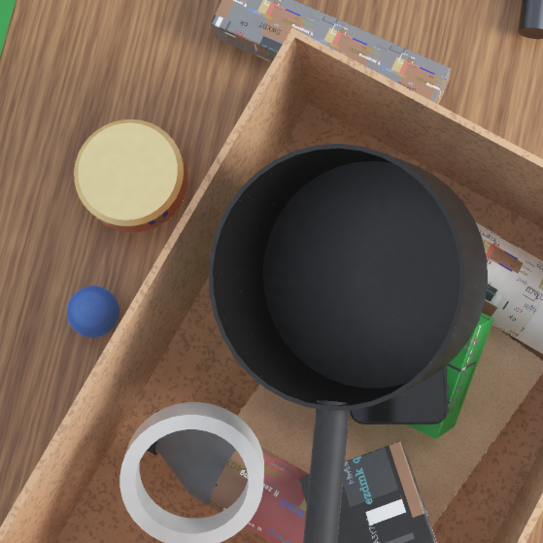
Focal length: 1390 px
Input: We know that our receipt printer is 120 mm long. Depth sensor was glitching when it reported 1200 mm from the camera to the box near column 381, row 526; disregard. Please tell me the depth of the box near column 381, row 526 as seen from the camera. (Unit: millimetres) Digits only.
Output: 918
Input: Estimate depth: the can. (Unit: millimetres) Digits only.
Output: 1072
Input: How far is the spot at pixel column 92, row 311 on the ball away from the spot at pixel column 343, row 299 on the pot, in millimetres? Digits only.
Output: 205
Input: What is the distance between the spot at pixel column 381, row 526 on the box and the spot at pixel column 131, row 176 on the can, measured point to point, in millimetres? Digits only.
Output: 341
